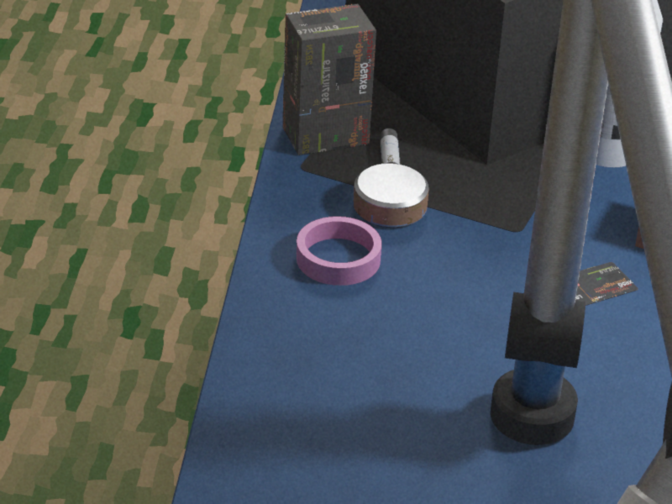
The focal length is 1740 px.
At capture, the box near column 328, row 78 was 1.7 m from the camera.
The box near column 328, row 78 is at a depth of 1.7 m.
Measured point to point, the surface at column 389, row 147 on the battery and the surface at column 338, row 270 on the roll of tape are 0.21 m apart.
